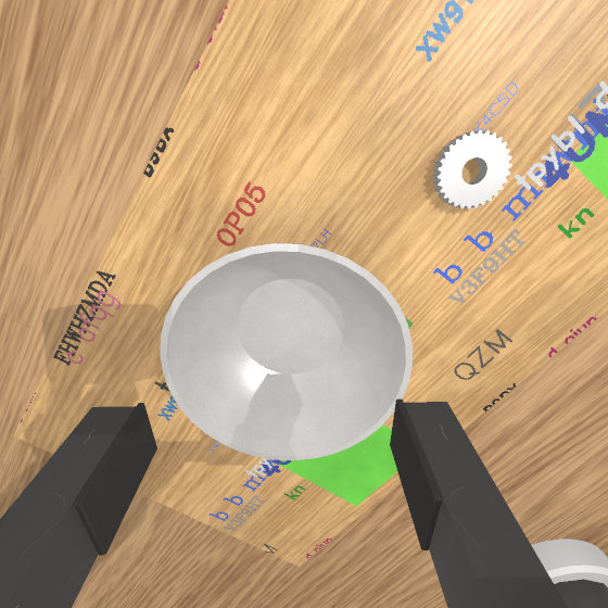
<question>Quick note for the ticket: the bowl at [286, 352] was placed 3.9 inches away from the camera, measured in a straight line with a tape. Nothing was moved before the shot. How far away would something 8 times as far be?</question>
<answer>31.2 inches.</answer>
